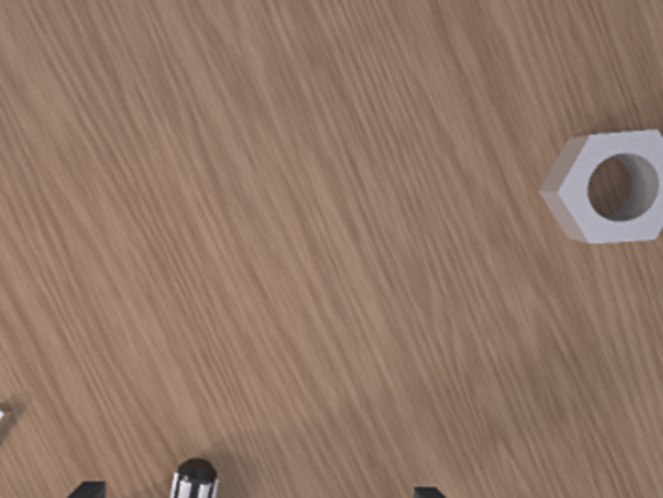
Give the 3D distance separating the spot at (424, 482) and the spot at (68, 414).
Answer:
15.8 centimetres
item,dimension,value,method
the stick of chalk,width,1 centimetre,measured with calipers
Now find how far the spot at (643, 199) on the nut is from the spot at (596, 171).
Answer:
2 centimetres
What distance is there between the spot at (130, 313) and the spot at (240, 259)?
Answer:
5.3 centimetres
